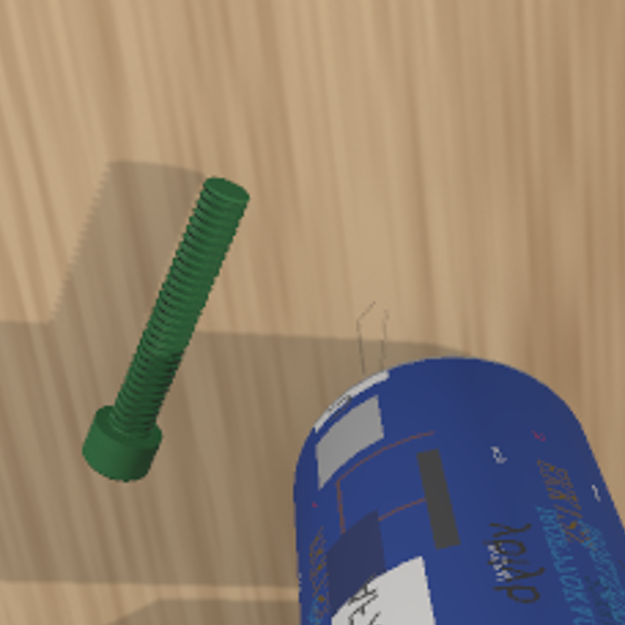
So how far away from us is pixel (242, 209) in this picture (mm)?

That's 214 mm.

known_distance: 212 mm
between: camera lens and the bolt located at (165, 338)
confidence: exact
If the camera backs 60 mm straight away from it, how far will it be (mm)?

That comes to 272 mm.

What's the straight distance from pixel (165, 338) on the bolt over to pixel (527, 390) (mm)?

I get 58 mm.

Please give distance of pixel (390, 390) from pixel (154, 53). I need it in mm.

63 mm

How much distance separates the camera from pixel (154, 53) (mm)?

That's 201 mm.

